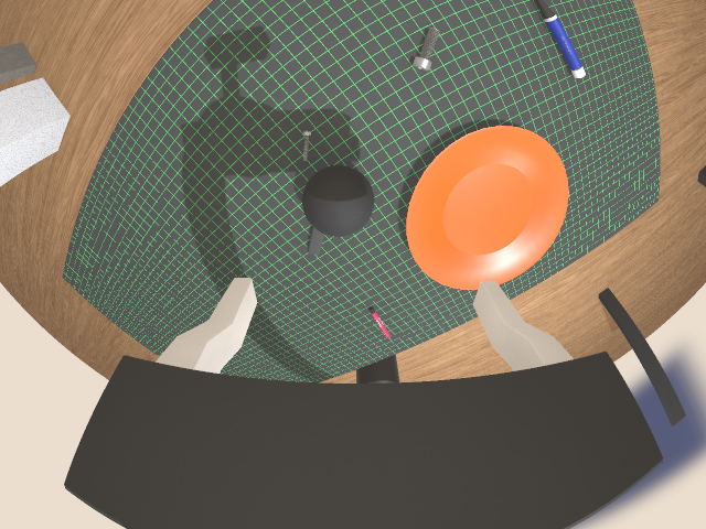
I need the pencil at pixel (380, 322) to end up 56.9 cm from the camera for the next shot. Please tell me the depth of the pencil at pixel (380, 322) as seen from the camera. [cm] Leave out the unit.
39.9
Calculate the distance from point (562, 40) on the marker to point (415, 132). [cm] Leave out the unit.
19.9
